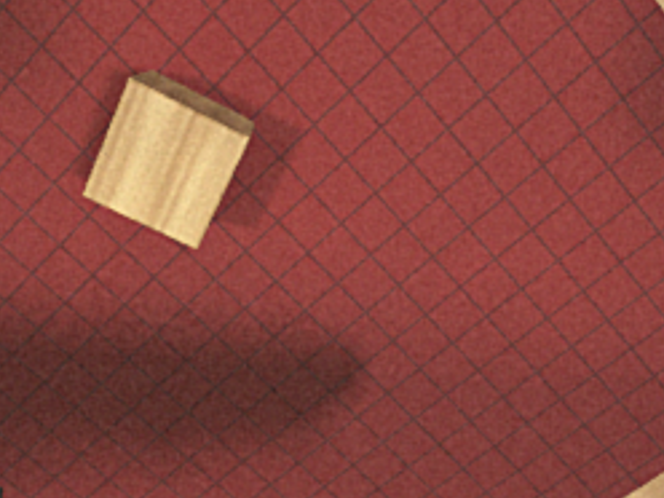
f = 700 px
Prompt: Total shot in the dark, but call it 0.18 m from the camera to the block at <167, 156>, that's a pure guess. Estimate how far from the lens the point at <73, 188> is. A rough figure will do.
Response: ~0.21 m

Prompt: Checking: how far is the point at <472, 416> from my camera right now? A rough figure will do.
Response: ~0.24 m

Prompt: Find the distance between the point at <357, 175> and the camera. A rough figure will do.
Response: ~0.21 m

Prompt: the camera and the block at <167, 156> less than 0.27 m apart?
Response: yes

